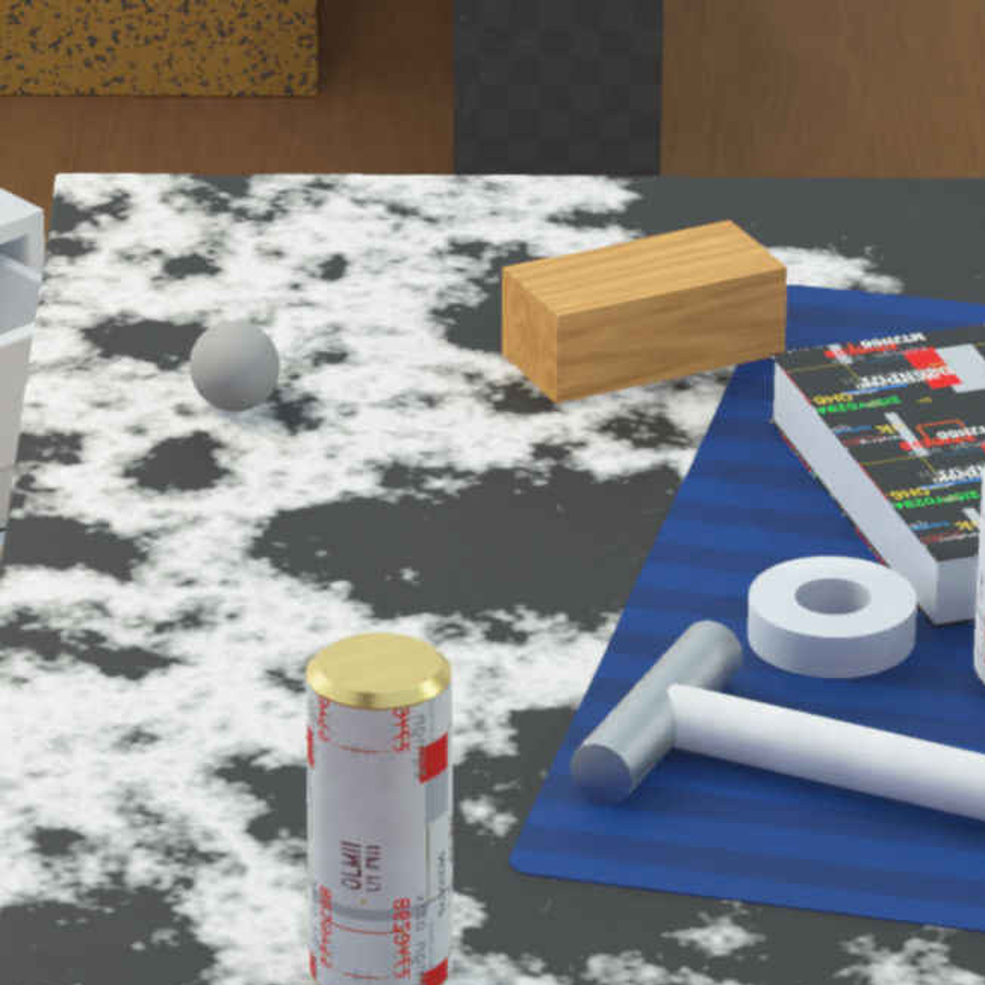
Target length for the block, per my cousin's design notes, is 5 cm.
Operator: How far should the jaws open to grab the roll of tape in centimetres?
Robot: 7 cm
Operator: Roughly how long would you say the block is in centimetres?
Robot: 13 cm
